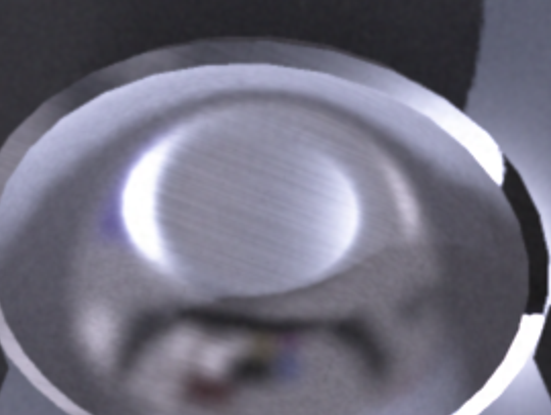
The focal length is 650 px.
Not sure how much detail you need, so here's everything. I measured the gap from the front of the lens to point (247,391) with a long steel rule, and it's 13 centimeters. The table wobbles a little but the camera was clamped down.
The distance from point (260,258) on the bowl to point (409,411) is 3.8 centimeters.
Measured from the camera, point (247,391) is 13 centimeters away.
